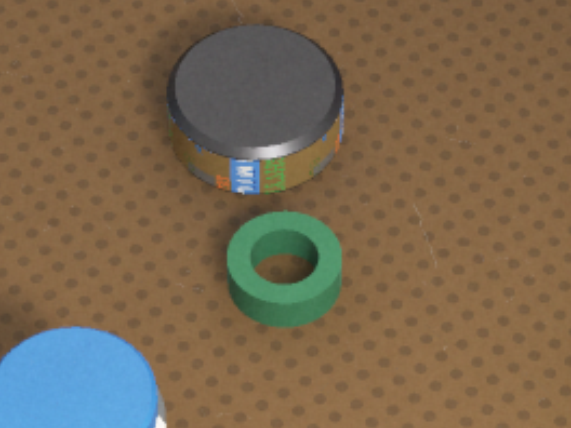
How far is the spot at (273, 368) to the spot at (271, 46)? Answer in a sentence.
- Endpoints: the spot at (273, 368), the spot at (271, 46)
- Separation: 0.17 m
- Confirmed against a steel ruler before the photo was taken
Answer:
It comes to 0.17 m.
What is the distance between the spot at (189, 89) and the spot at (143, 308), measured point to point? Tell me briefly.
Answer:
Straight line: 0.11 m.
